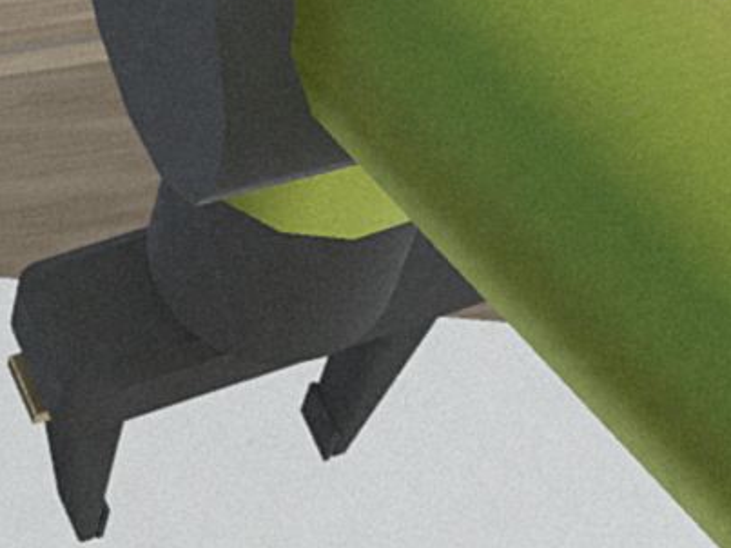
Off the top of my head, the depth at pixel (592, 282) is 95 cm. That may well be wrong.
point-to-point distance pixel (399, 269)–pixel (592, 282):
27.6 cm
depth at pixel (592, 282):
68.6 cm
